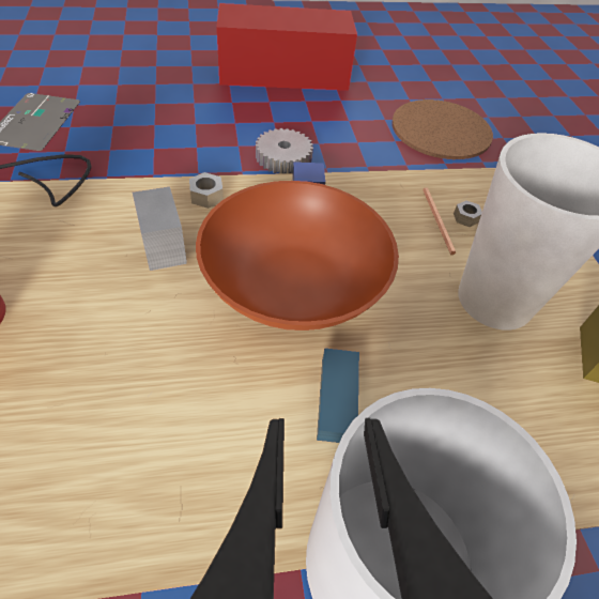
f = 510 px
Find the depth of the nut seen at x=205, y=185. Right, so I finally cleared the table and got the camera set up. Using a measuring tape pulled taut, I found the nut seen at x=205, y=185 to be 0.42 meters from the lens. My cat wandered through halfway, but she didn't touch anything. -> 0.42 meters
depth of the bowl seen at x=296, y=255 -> roughly 0.379 meters
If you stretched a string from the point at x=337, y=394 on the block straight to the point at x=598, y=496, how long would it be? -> roughly 0.155 meters
